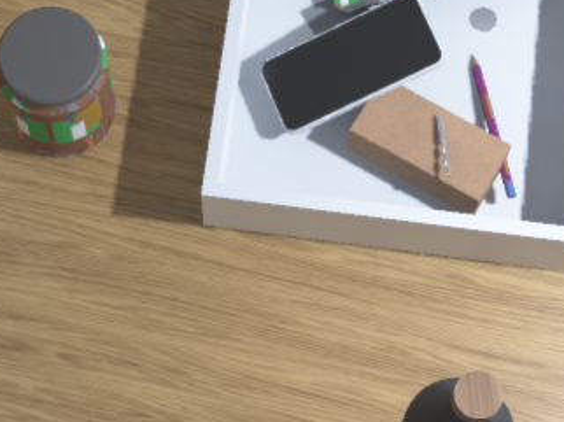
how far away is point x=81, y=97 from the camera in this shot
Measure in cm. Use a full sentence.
The camera is separated from point x=81, y=97 by 142 cm.
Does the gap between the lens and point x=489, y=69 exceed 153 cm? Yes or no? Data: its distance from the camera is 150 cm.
no
